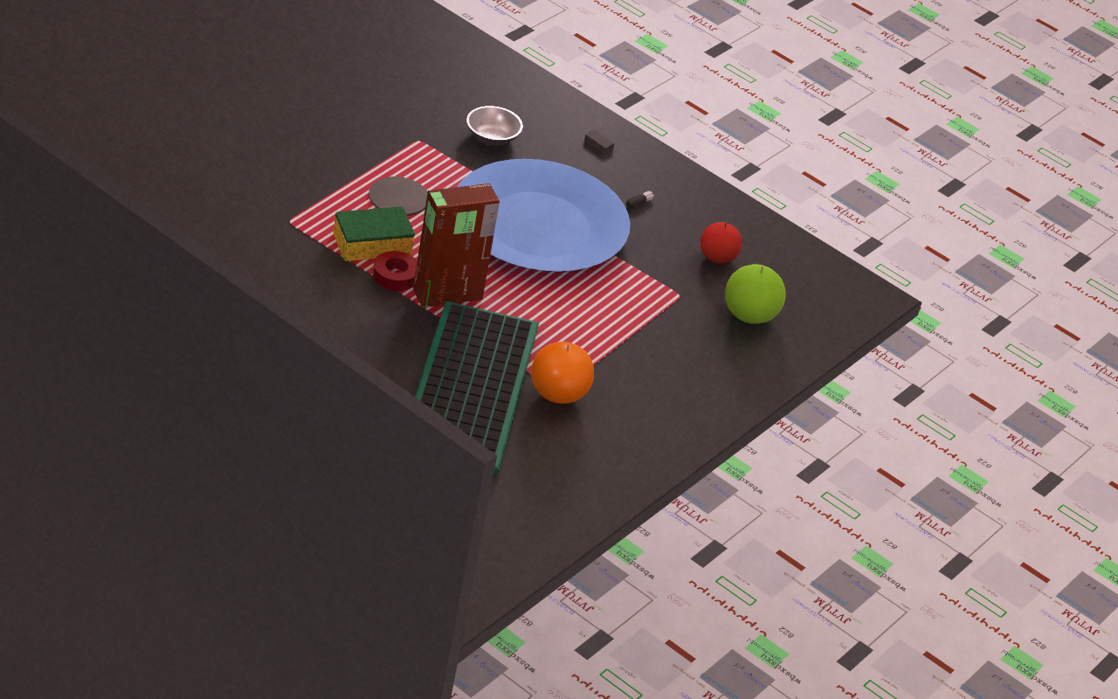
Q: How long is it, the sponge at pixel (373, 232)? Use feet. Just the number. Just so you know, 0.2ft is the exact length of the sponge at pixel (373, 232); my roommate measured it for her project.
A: 0.2
